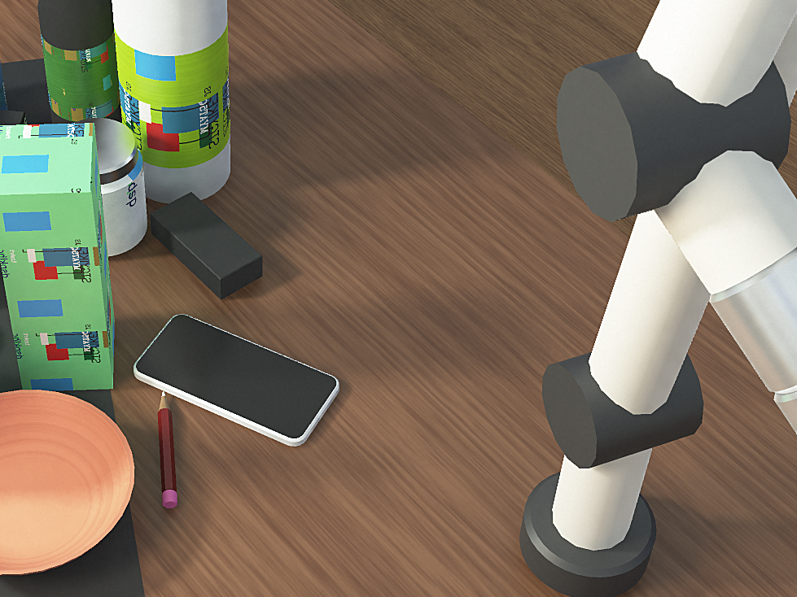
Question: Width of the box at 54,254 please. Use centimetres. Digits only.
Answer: 7.3

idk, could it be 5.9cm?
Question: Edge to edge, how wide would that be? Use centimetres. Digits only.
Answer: 7.3

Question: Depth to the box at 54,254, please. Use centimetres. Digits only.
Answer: 108.6

